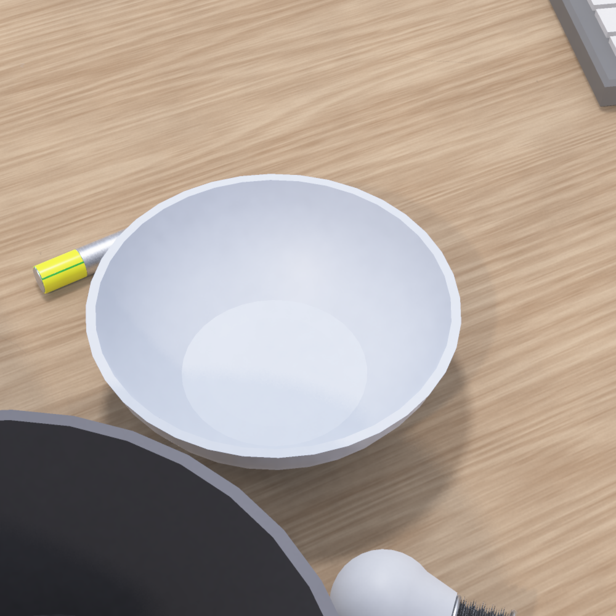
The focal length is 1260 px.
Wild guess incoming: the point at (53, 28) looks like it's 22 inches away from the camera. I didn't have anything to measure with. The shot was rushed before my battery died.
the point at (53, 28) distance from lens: 21.6 inches.
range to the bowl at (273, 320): 17.1 inches.
